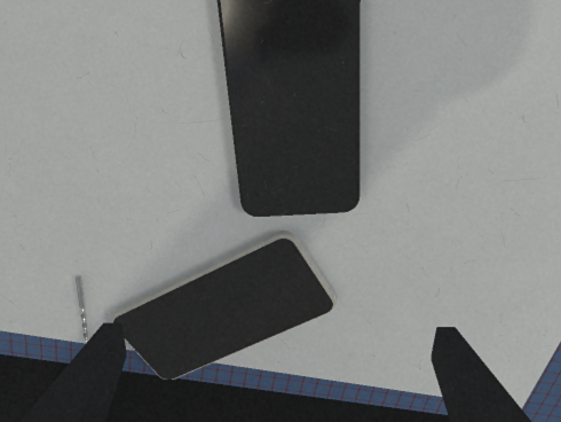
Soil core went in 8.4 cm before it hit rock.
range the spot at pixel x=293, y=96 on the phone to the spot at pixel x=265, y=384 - 23 cm
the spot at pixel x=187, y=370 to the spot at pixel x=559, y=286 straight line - 26.8 cm
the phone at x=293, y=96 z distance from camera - 29.5 cm
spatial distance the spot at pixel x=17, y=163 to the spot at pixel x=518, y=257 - 32.3 cm
